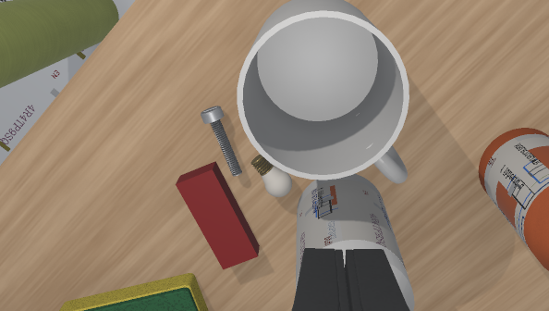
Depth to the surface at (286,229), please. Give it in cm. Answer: 42.9
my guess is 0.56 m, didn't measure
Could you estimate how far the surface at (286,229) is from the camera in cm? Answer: 42.9
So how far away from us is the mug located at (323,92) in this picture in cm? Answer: 38.6
